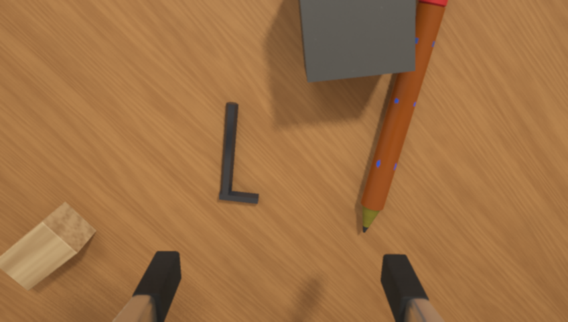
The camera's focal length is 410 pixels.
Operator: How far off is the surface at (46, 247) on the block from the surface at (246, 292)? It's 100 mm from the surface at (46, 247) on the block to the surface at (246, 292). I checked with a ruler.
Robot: 100 mm
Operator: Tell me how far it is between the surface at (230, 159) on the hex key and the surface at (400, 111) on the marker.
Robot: approx. 78 mm
